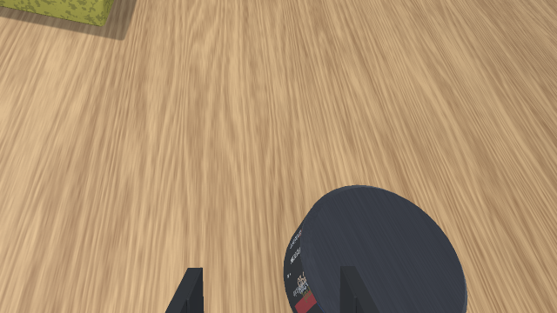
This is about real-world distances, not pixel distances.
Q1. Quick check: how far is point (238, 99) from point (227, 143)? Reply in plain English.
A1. It's about 0.041 m.

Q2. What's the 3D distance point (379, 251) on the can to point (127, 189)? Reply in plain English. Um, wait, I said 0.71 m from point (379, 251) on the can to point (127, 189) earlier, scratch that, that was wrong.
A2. Approximately 0.13 m.

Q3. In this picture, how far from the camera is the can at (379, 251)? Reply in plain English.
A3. 0.185 m, roughly.

